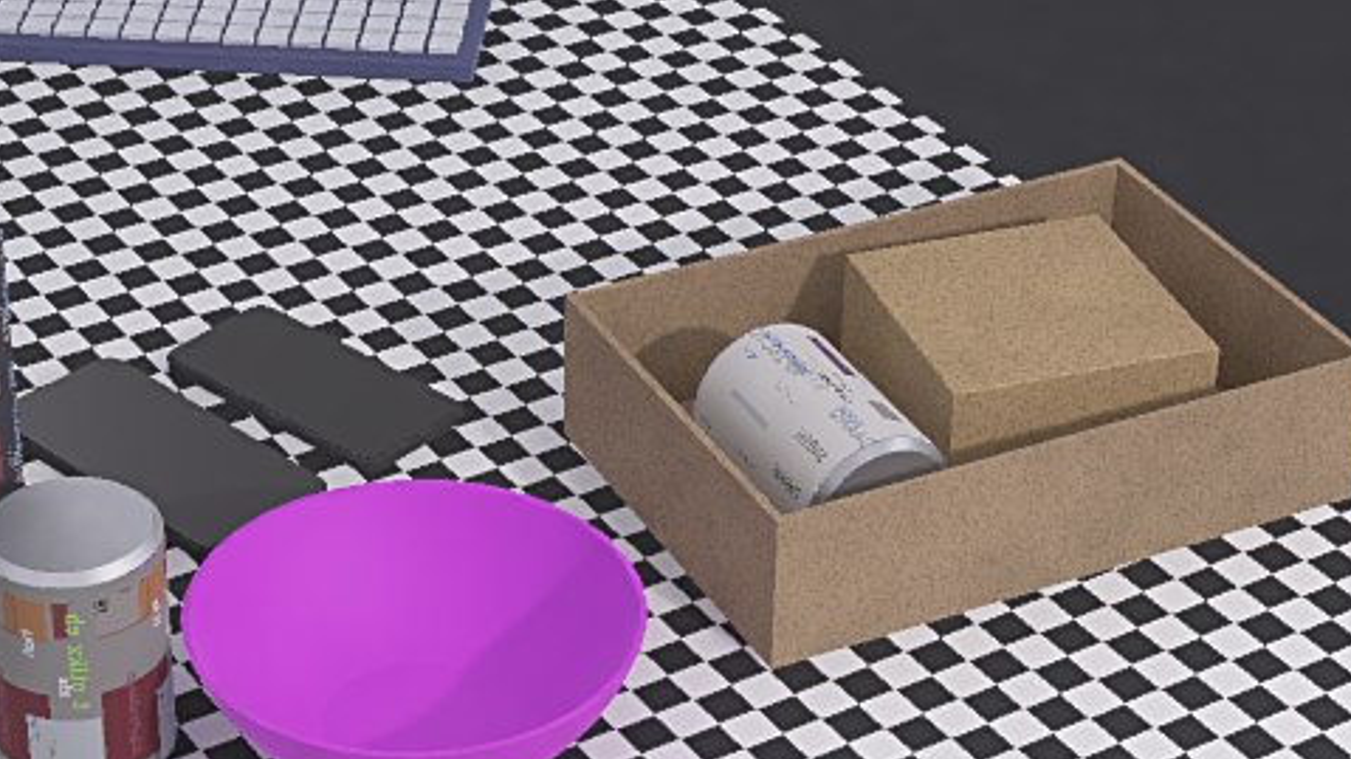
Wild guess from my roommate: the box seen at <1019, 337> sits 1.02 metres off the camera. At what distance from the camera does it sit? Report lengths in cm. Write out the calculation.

Actual span ≈ 15.2 cm
Edge pixels: (855, 368), (1186, 313)
Span in pixels = √((1186 − 855)² + (368 − 313)²) = 336 px
Focal length ≈ 3540 px
Distance = focal length × actual span / span in pixels = 3540 × 15.2 / 336 = 160.1 cm
